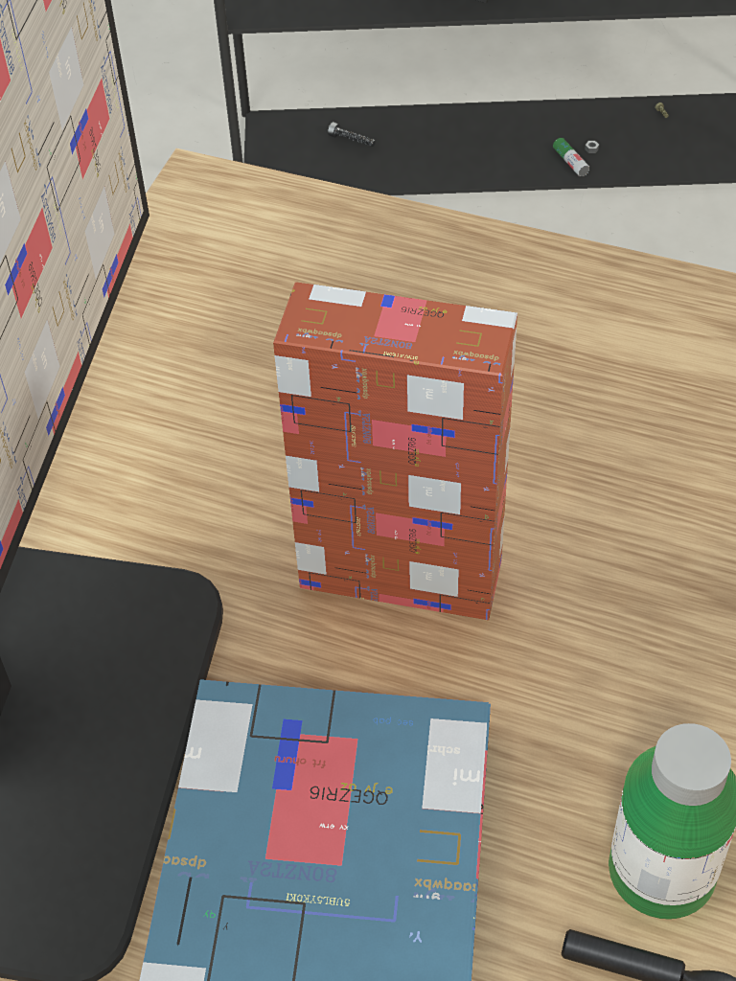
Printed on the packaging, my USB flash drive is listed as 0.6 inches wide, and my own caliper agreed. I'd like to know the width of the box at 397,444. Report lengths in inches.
4 inches
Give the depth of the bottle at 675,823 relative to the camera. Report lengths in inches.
25.2 inches
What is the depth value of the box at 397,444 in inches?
27.8 inches
